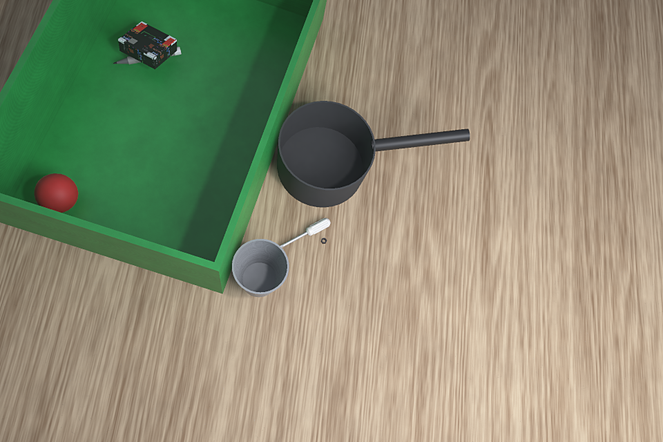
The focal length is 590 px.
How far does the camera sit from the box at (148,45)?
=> The camera is separated from the box at (148,45) by 42.2 inches.
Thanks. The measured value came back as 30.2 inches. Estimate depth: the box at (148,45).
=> The distance between the lens and the box at (148,45) is 30.2 inches.
